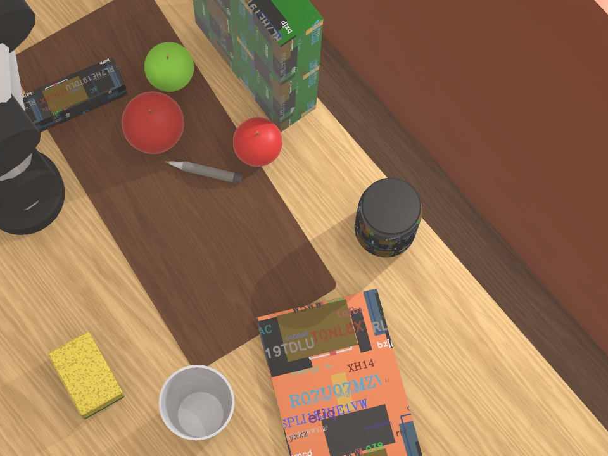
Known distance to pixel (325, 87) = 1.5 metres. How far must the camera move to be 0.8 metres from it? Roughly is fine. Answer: 0.7 metres
